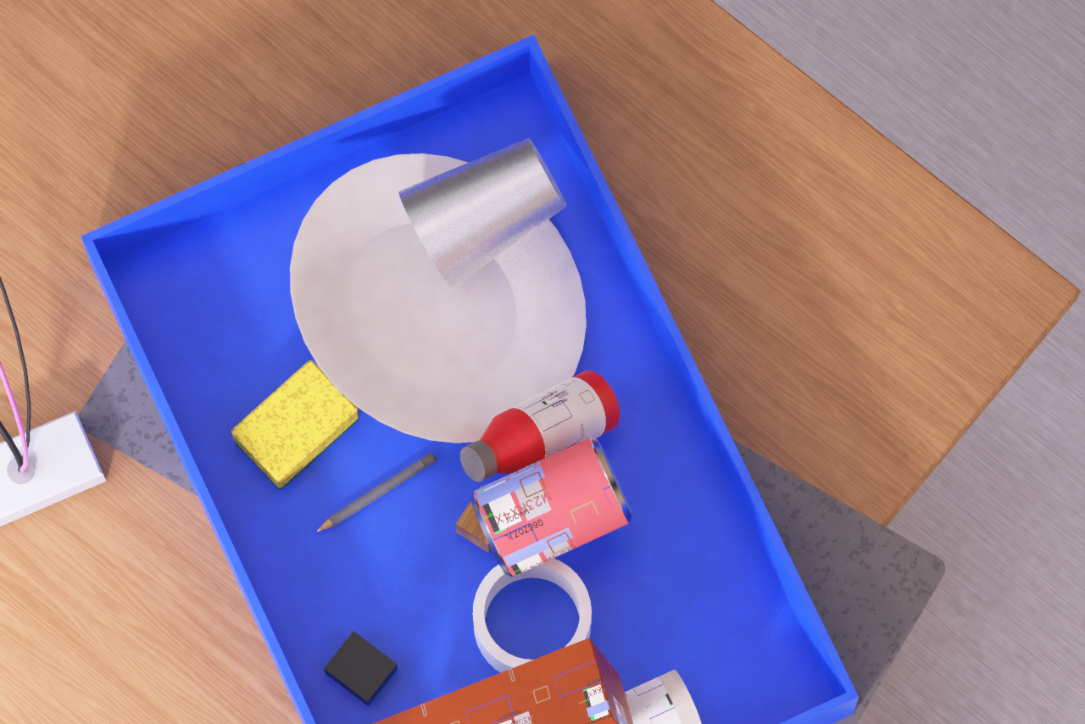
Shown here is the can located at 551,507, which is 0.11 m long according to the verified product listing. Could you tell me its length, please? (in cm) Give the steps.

Real size = 11.0 cm (your figure)
No estimate is needed, so the answer is 11.0 cm.
